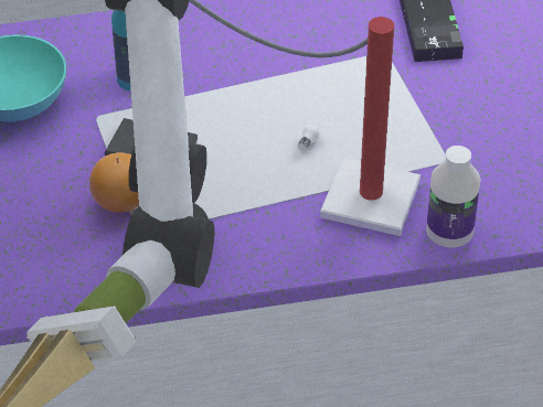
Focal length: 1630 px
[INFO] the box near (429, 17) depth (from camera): 2.26 metres.
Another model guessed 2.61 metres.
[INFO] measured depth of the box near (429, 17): 2.26 metres.
